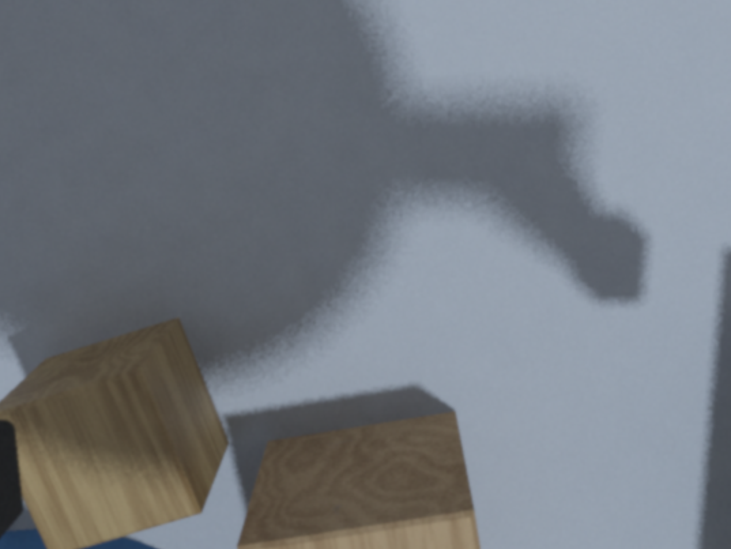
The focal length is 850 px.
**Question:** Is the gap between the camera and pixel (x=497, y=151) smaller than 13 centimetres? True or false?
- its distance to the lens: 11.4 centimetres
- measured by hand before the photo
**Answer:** True.

